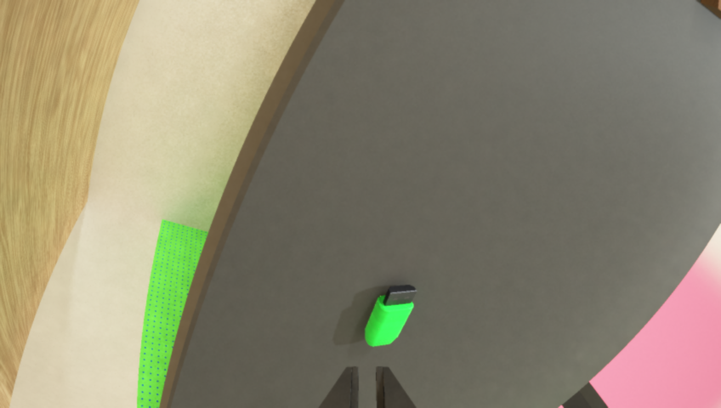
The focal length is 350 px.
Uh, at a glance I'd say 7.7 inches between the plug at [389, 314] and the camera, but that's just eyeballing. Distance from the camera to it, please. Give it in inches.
6
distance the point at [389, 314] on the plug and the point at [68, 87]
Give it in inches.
27.9
